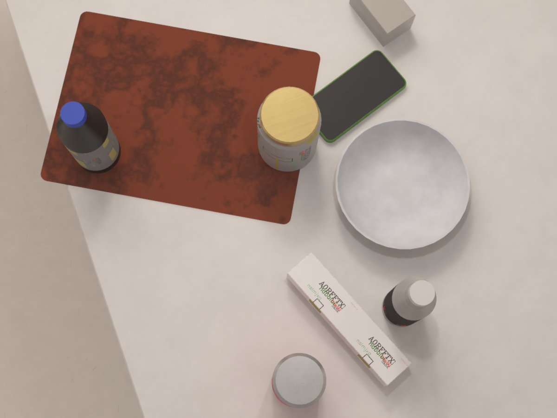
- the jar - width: 3.2 inches
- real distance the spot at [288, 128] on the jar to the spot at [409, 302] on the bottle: 10.5 inches
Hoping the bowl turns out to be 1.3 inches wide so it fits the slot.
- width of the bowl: 7.2 inches
